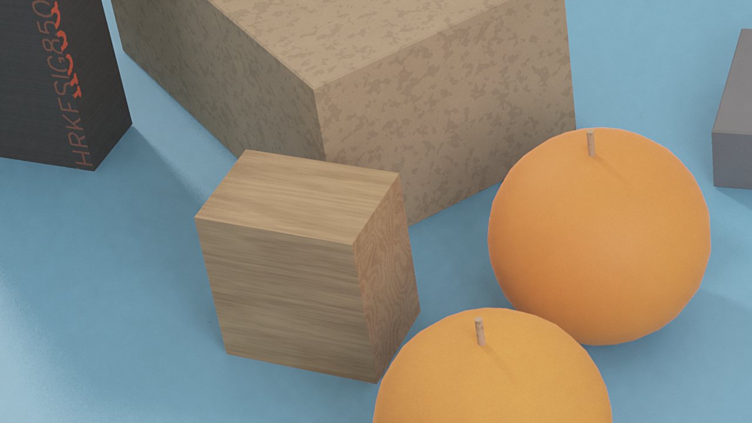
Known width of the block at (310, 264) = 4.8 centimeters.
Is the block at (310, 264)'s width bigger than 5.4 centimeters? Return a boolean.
false
